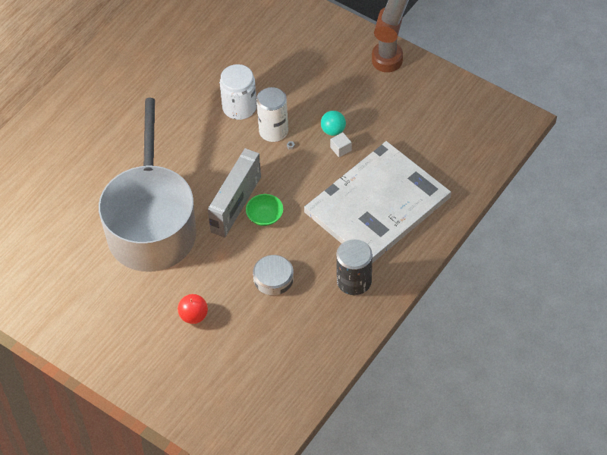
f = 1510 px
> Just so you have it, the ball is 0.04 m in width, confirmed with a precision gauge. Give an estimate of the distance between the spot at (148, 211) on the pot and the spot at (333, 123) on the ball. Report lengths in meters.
Approximately 0.34 m
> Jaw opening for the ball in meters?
0.04 m
